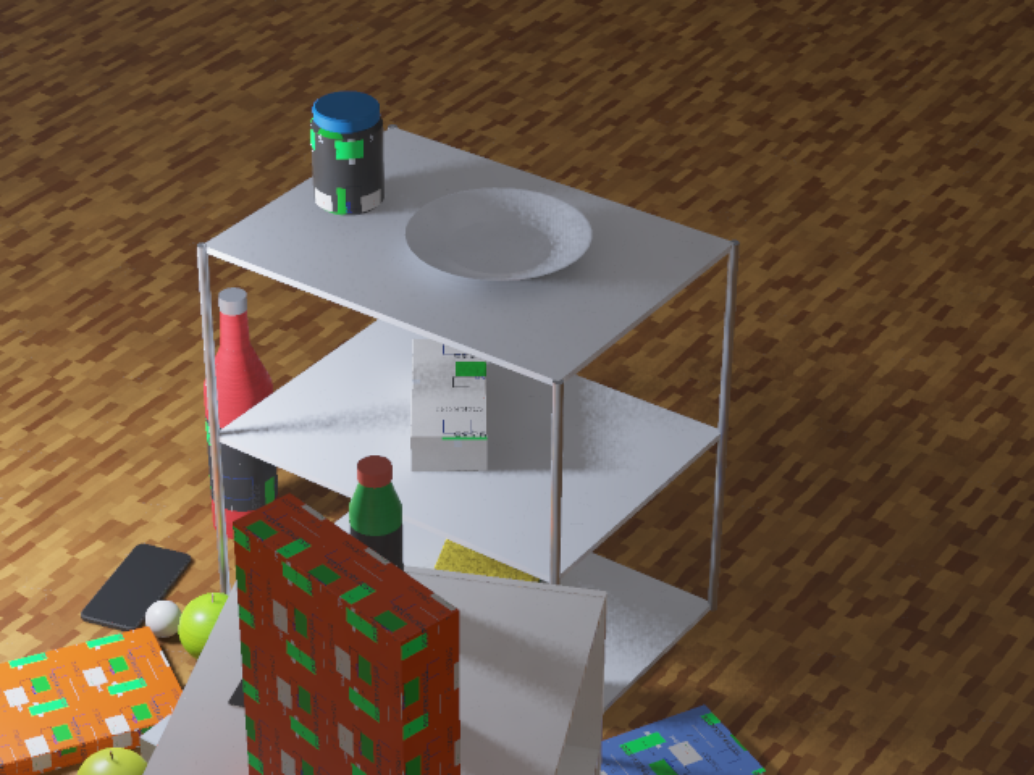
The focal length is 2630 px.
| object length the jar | 0.4 ft. |
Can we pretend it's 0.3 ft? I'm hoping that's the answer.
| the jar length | 0.4 ft. |
